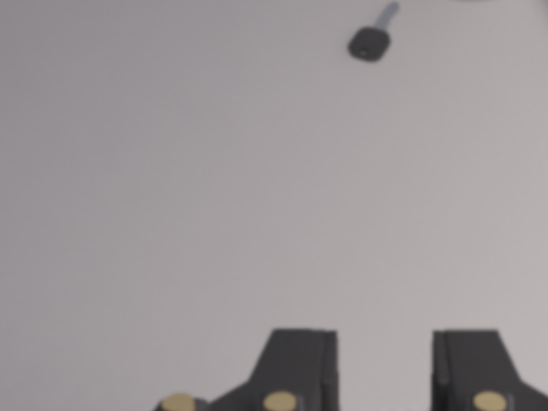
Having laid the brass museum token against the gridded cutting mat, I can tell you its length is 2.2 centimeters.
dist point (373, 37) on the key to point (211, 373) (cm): 17.7
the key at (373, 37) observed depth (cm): 39.2
